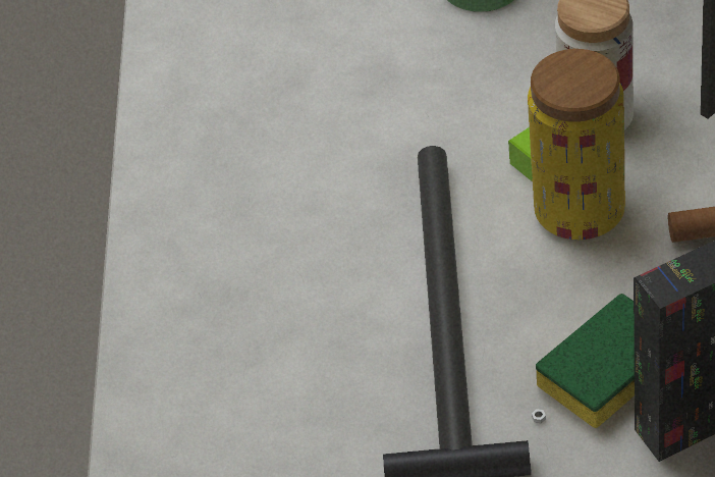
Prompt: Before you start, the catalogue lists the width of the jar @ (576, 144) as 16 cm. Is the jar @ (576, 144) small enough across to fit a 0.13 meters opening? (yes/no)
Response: no

